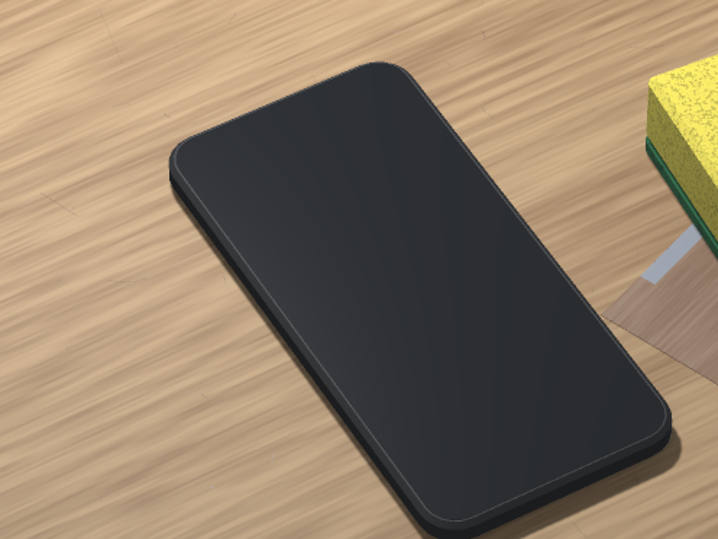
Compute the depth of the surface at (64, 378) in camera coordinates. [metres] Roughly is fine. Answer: approximately 1.5 metres
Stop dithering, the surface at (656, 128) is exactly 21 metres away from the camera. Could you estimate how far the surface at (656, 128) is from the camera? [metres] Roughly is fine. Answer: About 1.6 metres, going by the photo. Is 21 metres a typo?
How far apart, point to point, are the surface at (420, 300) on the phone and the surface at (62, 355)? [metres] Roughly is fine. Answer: approximately 0.1 metres
